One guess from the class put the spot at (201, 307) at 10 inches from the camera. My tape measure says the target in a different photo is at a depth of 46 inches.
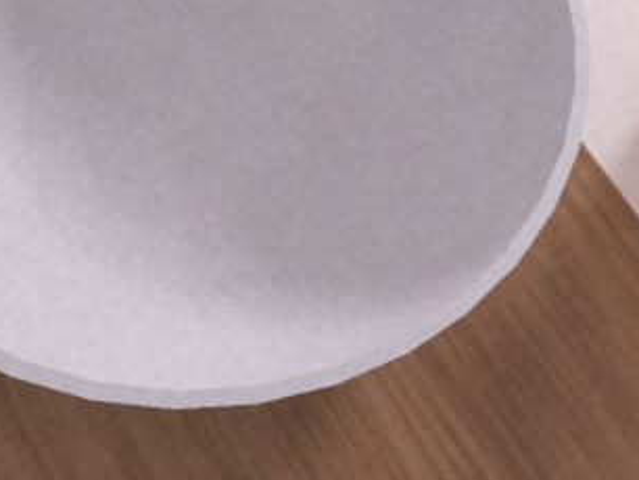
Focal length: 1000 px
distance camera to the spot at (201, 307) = 8.5 inches
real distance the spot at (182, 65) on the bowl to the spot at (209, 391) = 4 inches
